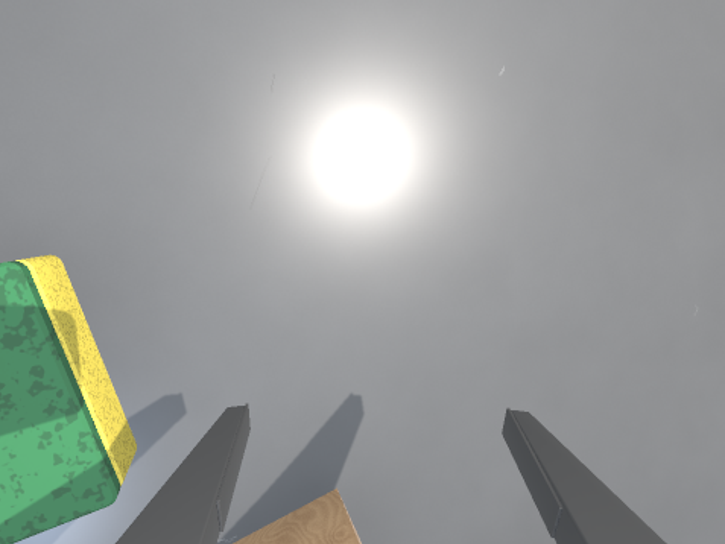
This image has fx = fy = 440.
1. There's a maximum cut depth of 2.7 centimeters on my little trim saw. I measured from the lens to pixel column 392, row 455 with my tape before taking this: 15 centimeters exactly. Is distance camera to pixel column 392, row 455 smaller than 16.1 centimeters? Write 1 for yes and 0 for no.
1
